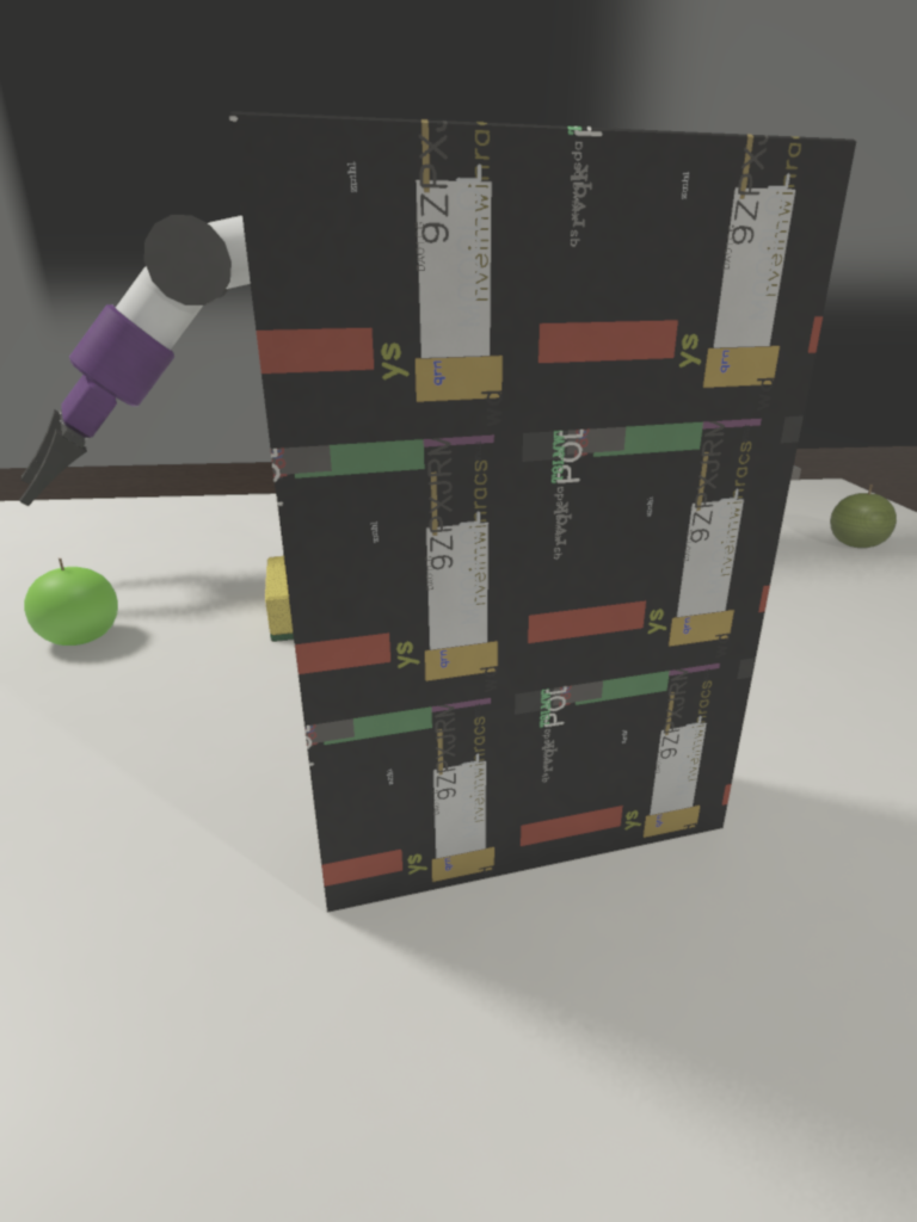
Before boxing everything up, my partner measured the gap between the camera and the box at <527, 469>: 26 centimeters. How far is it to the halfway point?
13 centimeters

